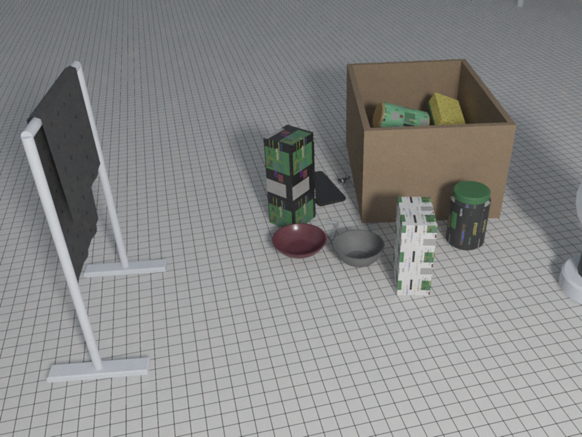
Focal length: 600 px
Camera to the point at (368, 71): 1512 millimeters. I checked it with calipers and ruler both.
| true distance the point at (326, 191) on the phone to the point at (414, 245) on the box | 409 millimeters. |
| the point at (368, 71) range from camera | 1512 millimeters. |
